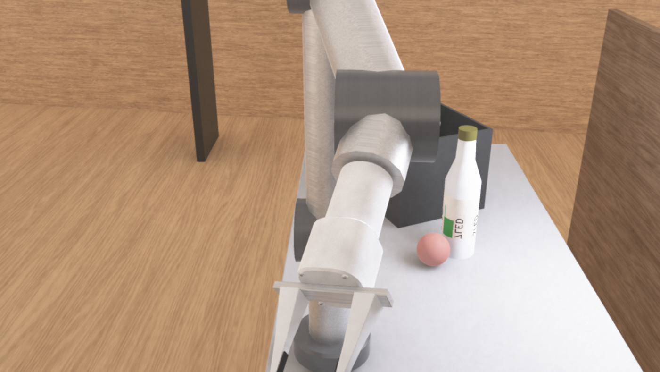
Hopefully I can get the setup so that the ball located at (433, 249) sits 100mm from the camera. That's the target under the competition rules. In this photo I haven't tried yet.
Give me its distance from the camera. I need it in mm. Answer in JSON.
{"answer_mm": 1061}
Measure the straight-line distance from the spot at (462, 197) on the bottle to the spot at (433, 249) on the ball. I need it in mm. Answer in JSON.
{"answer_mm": 100}
